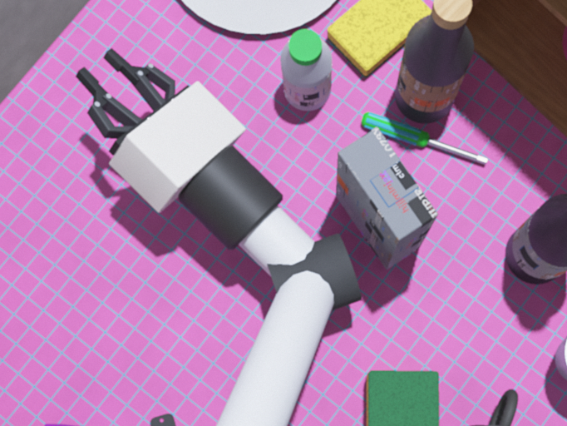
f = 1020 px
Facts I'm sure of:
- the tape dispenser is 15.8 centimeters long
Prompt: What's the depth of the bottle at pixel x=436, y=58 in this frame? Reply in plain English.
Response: It's roughly 85.9 centimeters from the lens.

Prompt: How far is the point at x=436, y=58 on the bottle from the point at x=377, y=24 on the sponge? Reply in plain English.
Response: Somewhere around 16.6 centimeters.

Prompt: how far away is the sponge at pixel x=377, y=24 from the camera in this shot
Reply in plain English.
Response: Looks like 101 centimeters.

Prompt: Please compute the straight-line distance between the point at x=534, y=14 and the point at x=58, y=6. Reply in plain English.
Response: approx 61.1 centimeters

